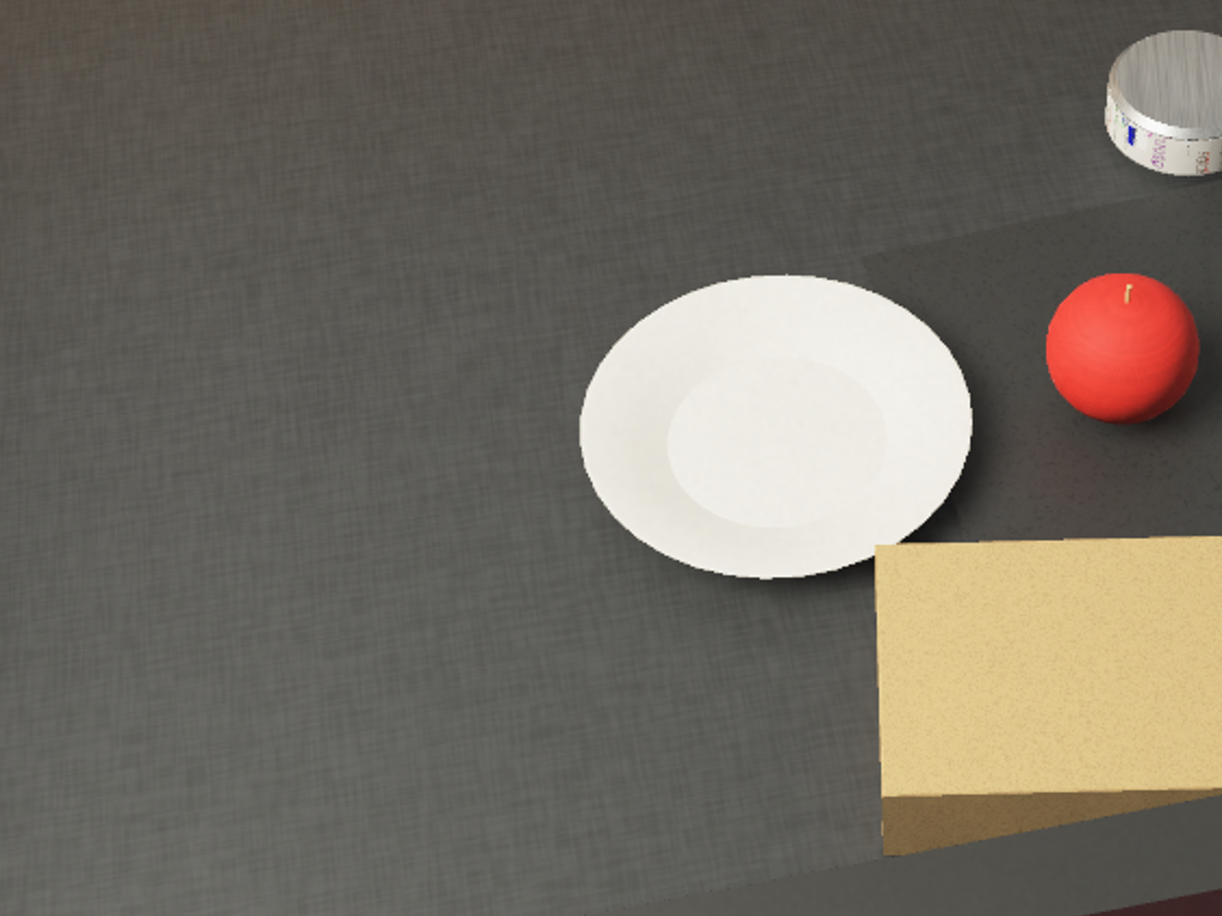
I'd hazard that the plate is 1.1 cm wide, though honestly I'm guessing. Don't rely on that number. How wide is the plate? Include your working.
Depth ~ 115.8 cm
Edges: (582, 426), (971, 426)
Span in the image = 971 - 582 = 389 px
Focal length ~ 2380 px
Physical span = depth * span in the image / focal length = 115.8 * 389 / 2380 = 18.9 cm
